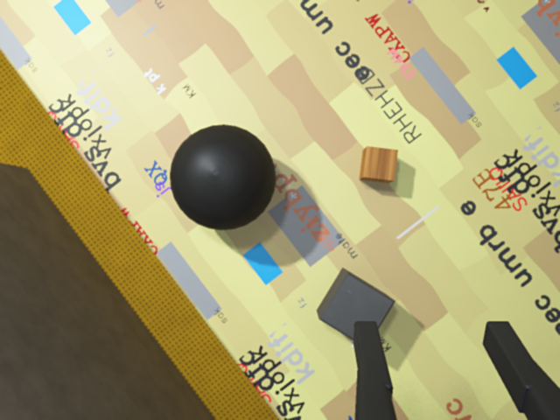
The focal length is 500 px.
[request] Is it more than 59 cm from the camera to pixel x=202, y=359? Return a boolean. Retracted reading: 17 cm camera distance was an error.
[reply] True
